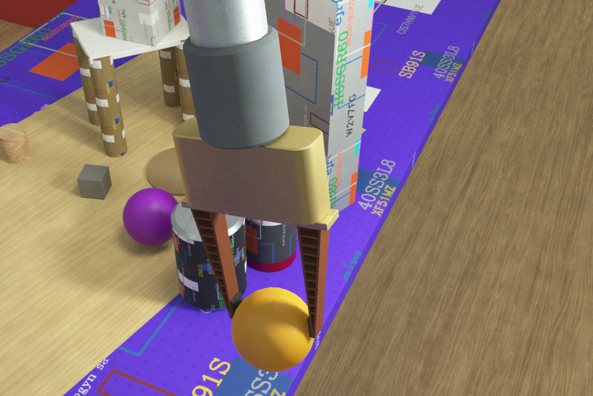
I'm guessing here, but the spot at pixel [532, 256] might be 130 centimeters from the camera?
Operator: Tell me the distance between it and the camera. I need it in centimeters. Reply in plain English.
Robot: The camera is 218.9 centimeters from the spot at pixel [532, 256].
